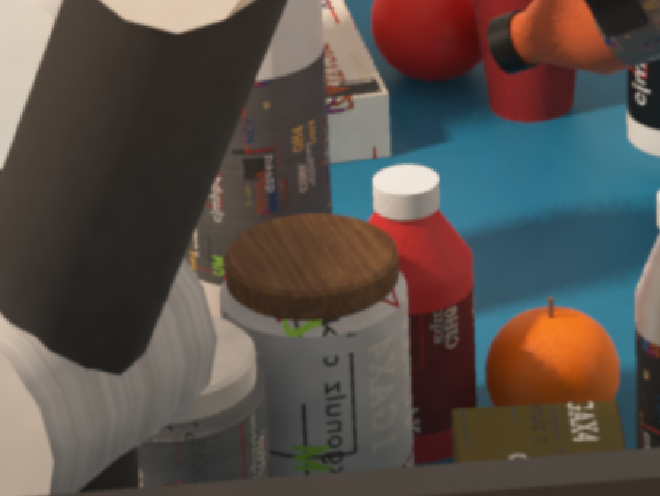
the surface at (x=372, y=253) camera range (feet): 5.7
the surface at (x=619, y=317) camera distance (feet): 6.4
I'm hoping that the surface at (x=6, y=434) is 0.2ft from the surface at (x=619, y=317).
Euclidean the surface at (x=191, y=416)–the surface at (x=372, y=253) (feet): 0.4
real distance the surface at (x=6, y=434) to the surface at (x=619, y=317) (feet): 1.8
